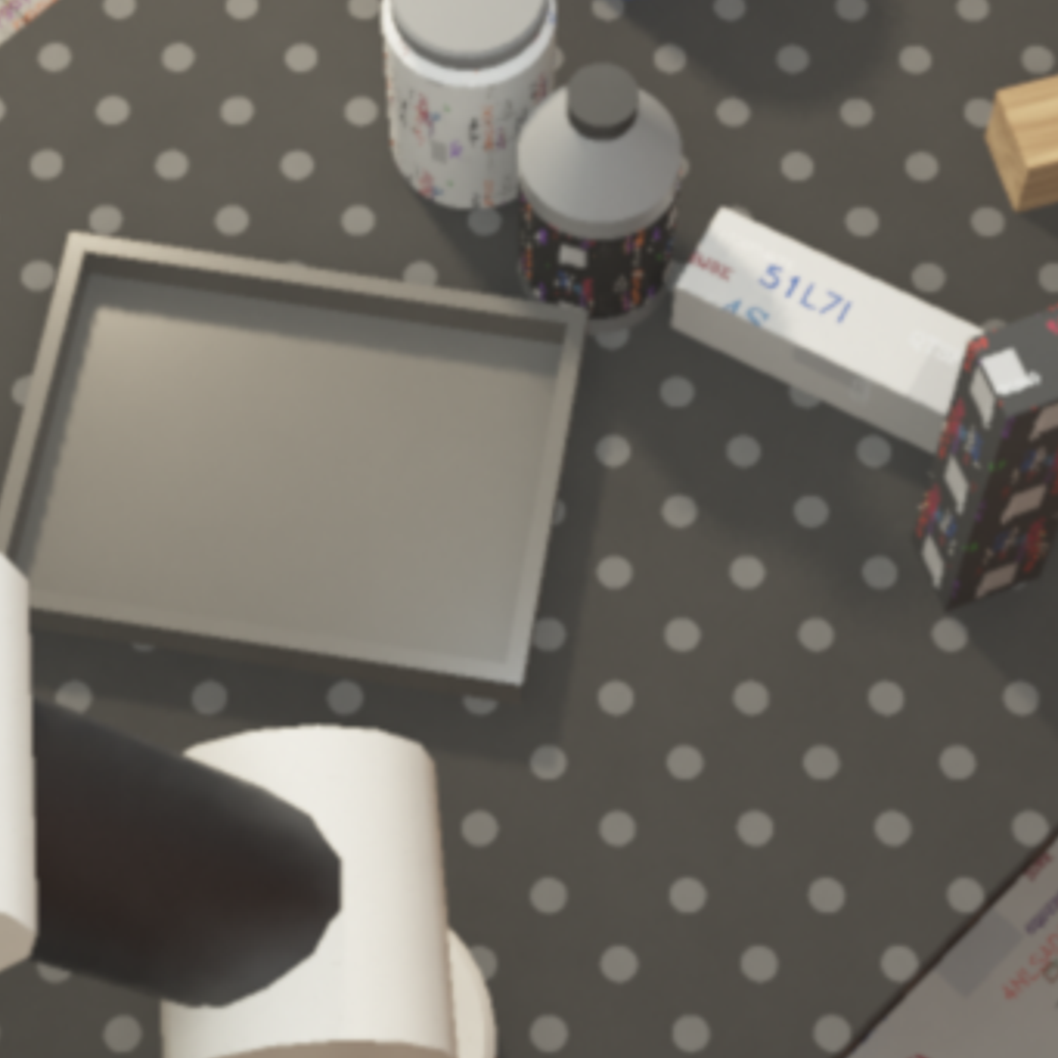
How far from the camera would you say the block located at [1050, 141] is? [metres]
Roughly 1.45 metres.
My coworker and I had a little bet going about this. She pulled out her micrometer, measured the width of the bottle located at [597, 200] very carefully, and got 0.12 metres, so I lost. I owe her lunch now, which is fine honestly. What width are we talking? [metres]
It's 0.12 metres, as stated.
